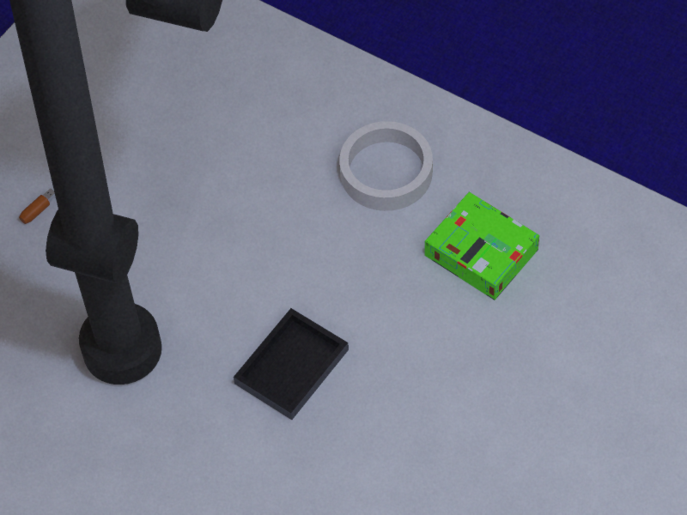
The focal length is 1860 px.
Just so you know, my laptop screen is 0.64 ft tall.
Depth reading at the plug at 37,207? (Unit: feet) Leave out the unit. 6.1
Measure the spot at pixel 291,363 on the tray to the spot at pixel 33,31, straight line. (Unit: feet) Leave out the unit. 1.7
